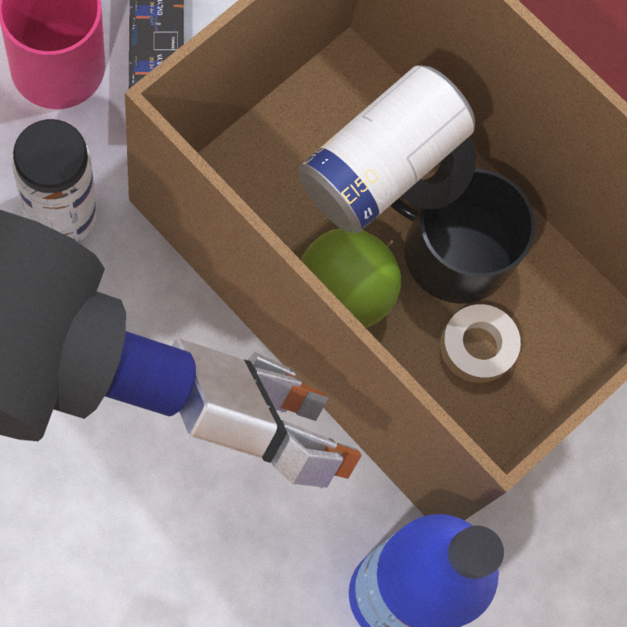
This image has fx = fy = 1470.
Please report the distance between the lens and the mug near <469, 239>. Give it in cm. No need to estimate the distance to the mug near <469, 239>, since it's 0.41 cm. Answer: Roughly 123.4 cm. The 0.41 cm figure must have the wrong number or unit.
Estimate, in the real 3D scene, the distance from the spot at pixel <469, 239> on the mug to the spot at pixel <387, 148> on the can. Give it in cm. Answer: 21.2 cm.
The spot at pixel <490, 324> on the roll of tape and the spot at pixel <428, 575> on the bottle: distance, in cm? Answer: 32.2 cm.
